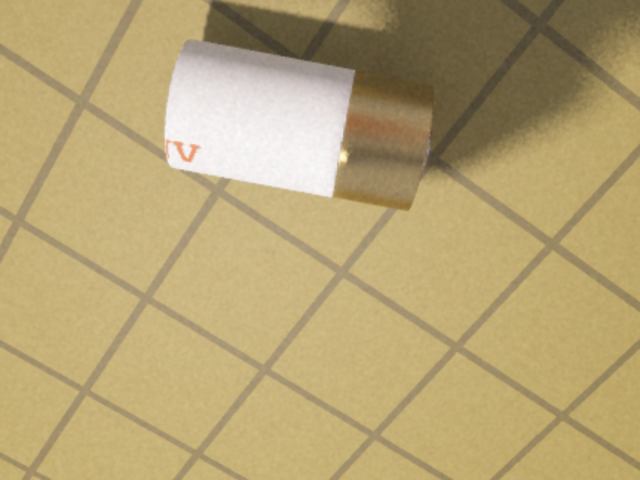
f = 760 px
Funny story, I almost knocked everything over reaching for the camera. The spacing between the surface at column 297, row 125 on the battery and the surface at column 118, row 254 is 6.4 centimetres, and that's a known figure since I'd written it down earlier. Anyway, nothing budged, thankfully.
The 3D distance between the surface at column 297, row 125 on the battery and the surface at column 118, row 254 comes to 6.4 centimetres.
